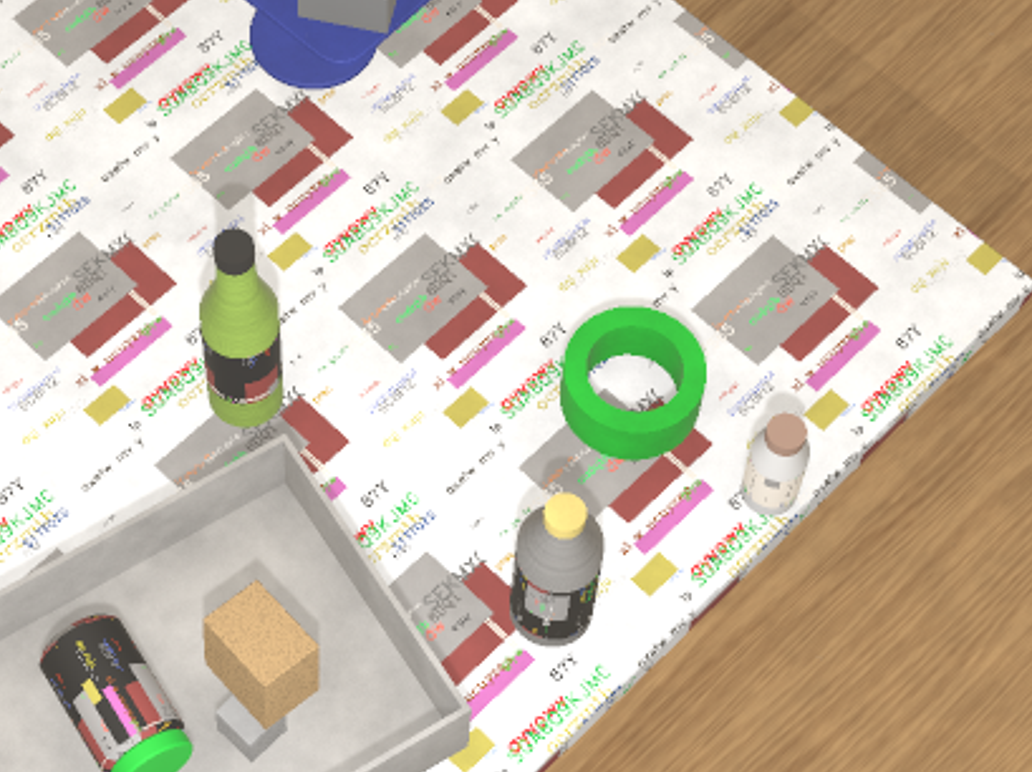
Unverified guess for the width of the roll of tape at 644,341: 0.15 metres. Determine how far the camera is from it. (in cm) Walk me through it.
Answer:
Physical size: about 11.1 cm
Edges: (561, 382), (705, 382)
Size in the image = 705 - 561 = 144 px
Focal length: about 2710 px
Distance = focal length * physical size / size in the image = 2710 * 11.1 / 144 = 208.9 cm
